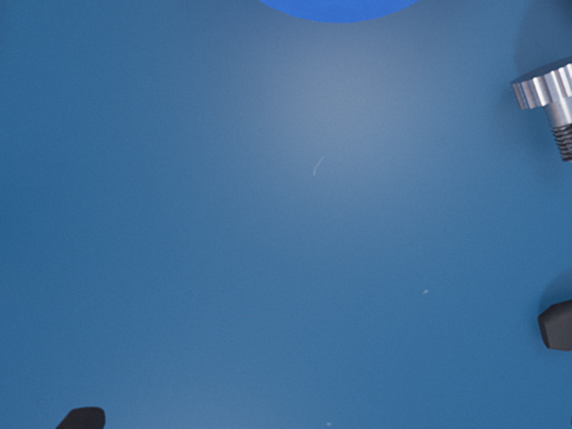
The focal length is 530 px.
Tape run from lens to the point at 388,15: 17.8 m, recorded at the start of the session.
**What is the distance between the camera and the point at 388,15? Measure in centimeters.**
It looks closer to 17.8 cm, so I'd double-check that 17.8 m.

